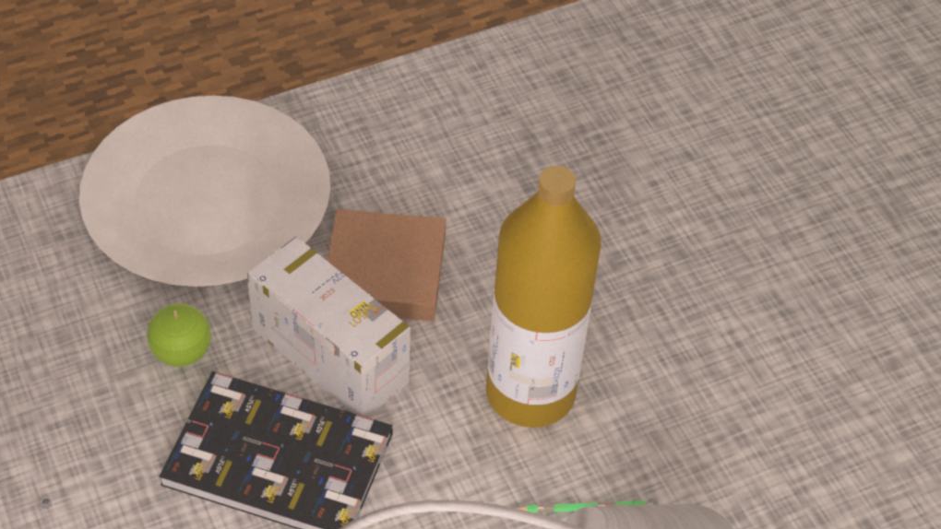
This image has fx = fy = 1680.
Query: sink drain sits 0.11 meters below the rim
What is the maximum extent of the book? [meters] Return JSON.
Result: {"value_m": 0.19}
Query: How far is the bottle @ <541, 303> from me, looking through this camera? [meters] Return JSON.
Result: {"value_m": 1.45}
